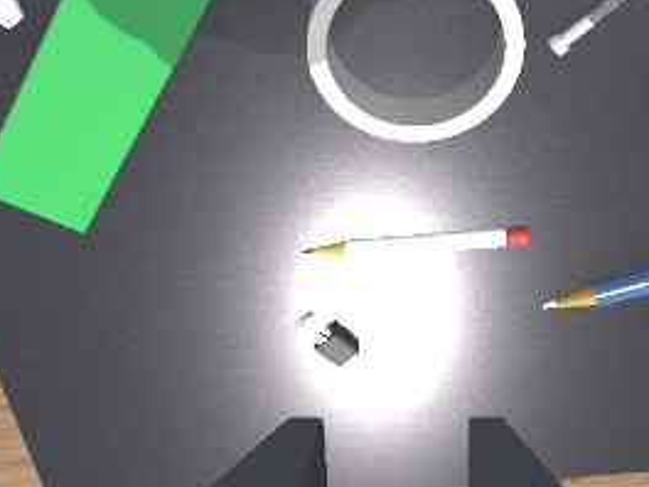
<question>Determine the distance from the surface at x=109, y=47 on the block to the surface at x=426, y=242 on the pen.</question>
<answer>19 cm</answer>
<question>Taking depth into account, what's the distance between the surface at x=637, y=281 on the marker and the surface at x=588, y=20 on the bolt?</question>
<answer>15.1 cm</answer>
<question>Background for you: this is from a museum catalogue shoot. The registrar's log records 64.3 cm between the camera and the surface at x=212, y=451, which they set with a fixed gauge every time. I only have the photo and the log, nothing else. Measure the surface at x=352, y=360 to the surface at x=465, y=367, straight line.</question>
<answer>6.7 cm</answer>
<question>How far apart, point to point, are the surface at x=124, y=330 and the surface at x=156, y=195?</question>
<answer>9.7 cm</answer>
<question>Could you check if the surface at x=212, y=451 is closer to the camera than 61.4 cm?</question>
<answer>No</answer>
